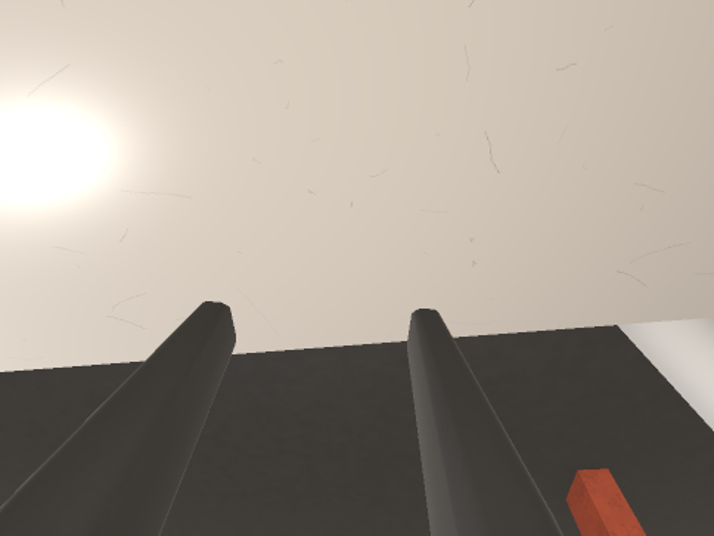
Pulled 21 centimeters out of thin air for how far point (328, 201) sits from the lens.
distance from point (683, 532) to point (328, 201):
282 centimeters
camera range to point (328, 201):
13 centimeters
